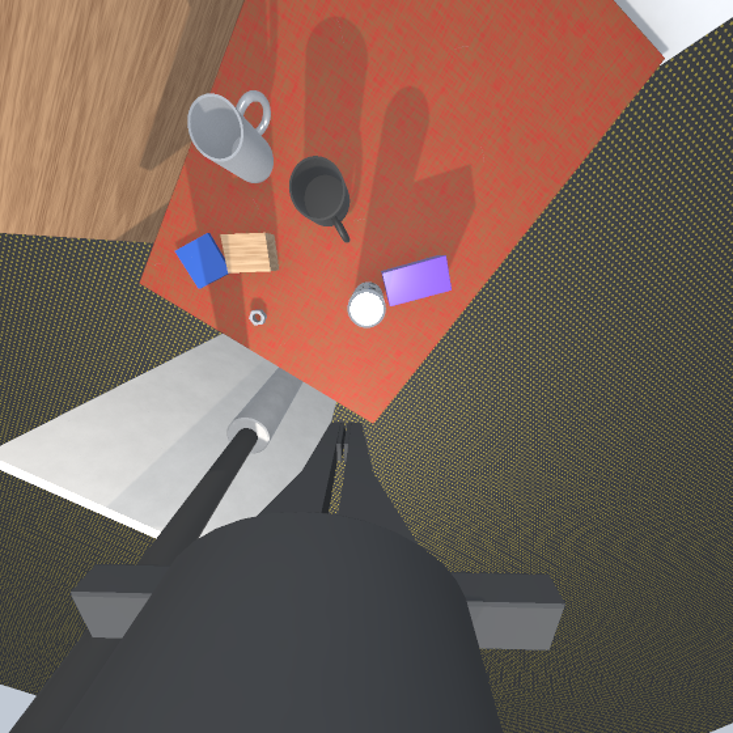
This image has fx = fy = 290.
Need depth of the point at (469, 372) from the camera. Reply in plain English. 135 cm or so.
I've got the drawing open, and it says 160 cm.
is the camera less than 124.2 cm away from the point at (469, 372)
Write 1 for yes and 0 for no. 0
